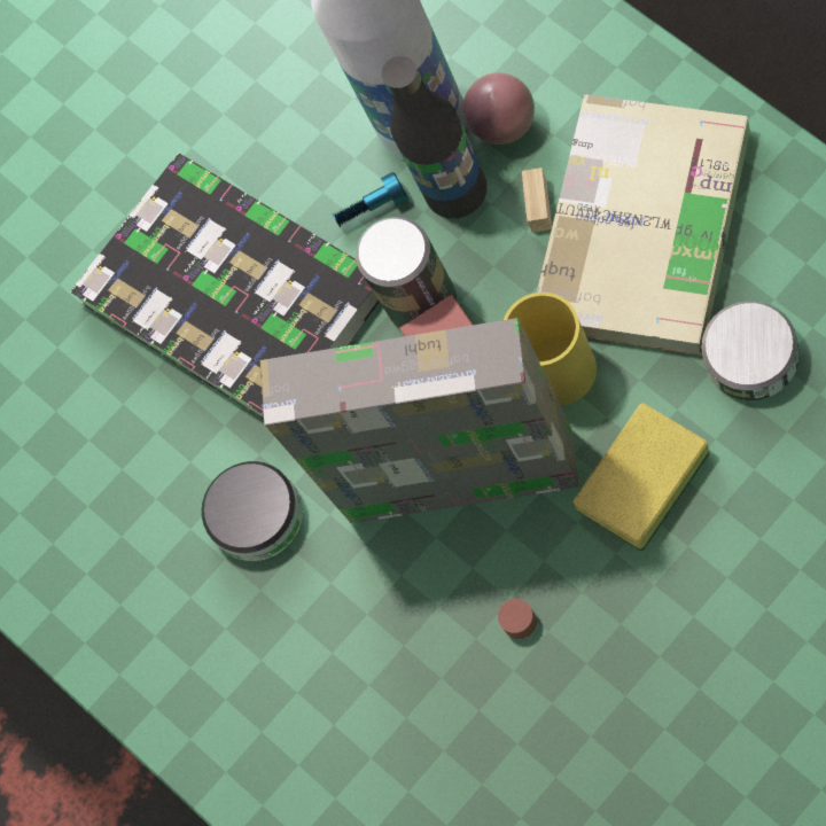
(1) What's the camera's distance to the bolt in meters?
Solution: It's about 2.06 meters away.
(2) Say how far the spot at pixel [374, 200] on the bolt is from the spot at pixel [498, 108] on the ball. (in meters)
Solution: Approximately 0.15 meters.
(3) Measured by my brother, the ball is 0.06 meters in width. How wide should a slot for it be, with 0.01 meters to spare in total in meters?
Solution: That comes to 0.07 meters.
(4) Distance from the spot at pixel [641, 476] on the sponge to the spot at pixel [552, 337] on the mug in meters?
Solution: 0.15 meters
